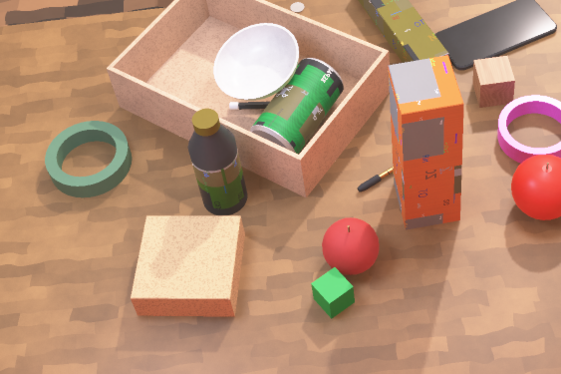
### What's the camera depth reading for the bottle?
1.23 m

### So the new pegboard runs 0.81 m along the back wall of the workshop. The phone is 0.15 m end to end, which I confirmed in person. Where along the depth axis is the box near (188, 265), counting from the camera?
1.22 m

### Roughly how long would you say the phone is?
0.15 m

